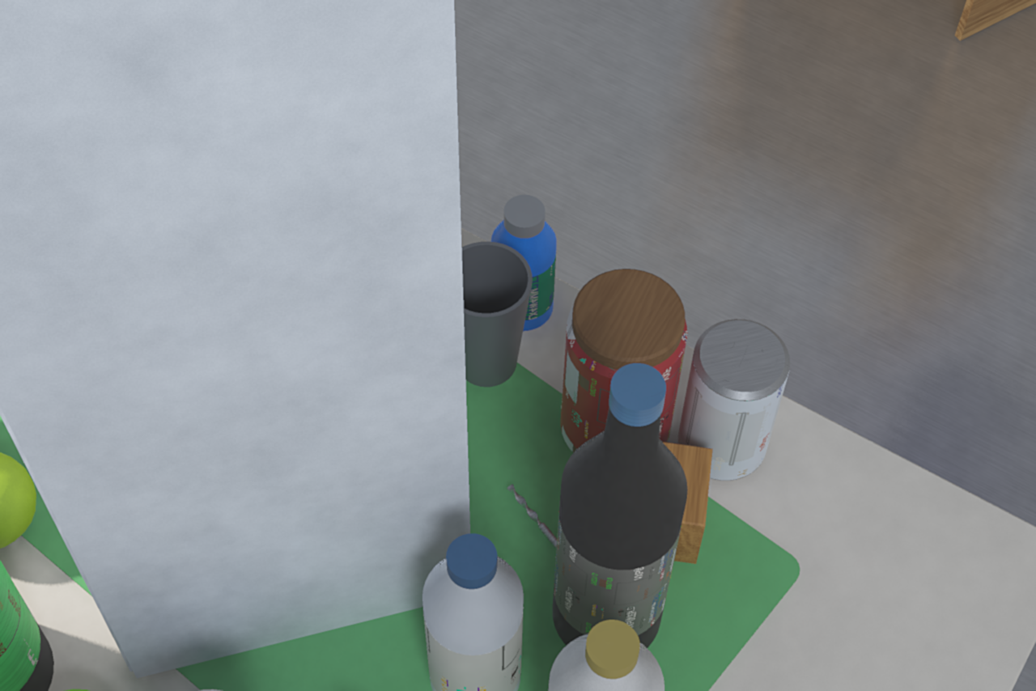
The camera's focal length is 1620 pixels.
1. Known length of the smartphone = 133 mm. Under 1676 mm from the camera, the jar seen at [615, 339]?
Yes
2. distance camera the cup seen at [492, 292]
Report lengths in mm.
1204
